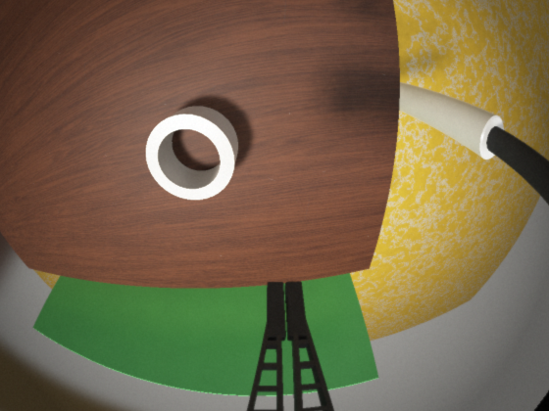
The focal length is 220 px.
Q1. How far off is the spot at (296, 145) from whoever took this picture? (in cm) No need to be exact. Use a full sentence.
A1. Measured from the camera, the spot at (296, 145) is 27 centimetres away.

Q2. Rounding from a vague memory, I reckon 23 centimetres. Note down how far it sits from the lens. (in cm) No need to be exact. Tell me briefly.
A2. The depth of the spot at (296, 145) is 27 centimetres.

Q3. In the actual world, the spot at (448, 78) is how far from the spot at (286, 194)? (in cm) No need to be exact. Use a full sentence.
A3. The segment joining the spot at (448, 78) and the spot at (286, 194) has a length of 142 centimetres.

